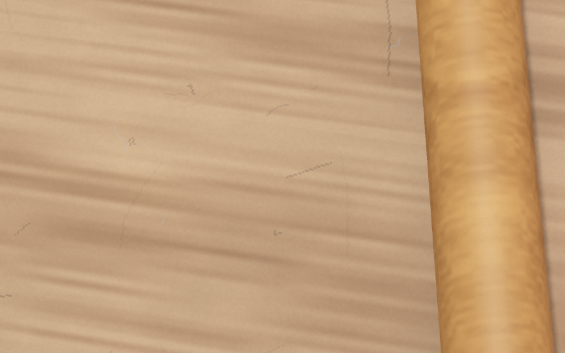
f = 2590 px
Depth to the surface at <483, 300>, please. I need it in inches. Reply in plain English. Measured from the camera, the surface at <483, 300> is 22.3 in away.
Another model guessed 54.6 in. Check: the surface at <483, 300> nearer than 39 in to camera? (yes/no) yes
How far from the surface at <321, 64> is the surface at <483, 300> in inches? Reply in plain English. In the real scene, the surface at <483, 300> and the surface at <321, 64> are separated by 3.6 in, point to point.
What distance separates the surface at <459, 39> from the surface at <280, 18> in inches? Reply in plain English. As the crow flies, the surface at <459, 39> to the surface at <280, 18> is 2.3 in.
